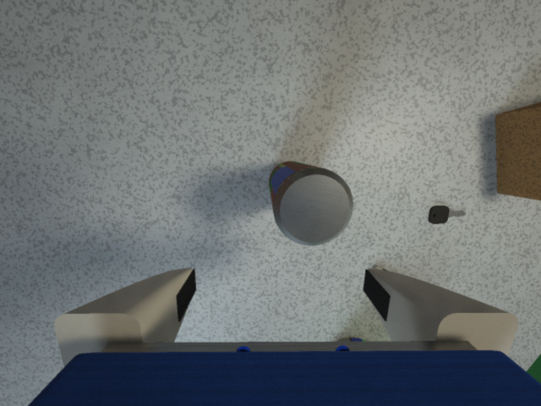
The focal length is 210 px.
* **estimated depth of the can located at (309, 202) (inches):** 5.3
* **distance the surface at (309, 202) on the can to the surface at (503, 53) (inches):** 12.3
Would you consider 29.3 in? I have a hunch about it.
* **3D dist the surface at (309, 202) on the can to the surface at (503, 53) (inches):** 12.3
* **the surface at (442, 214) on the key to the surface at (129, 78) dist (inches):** 16.3
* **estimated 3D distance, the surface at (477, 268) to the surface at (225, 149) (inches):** 15.2
